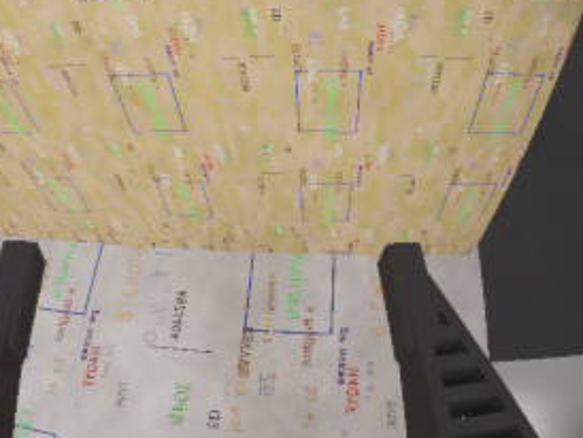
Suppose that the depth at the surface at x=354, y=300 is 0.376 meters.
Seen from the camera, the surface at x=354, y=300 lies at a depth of 0.376 meters.
